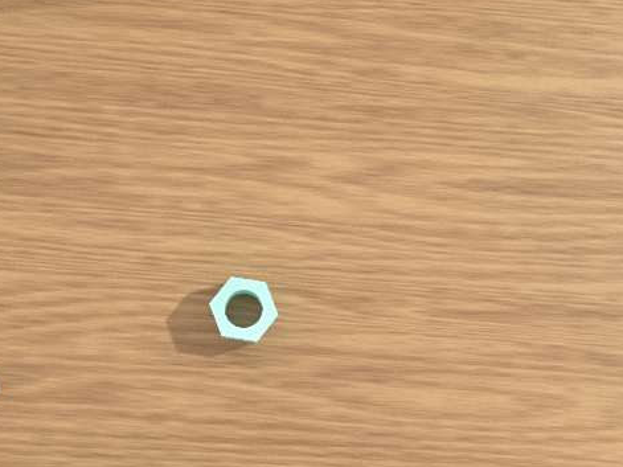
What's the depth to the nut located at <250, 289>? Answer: 468 mm from the camera.
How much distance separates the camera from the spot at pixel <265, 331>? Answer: 477 mm from the camera.
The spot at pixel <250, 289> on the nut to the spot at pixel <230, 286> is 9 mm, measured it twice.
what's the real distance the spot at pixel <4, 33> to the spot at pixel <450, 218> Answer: I get 229 mm.
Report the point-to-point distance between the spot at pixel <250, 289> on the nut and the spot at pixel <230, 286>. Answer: According to the information above, 9 mm.
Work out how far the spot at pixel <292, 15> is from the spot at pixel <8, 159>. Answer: I get 151 mm.
